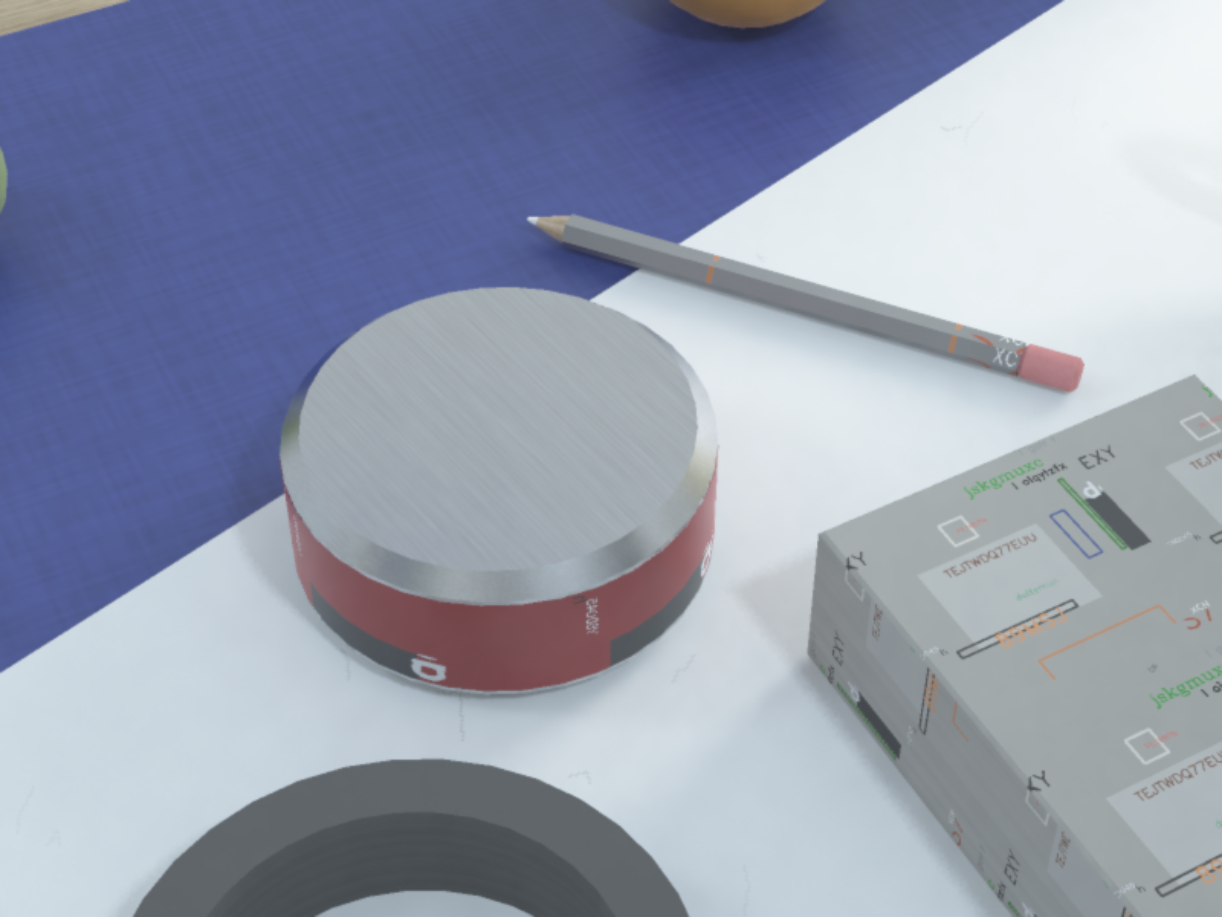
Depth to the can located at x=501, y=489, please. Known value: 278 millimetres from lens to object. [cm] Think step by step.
Distance from the camera = 27.8 cm (from the question)
No estimate is needed, so the answer is 27.8 cm.
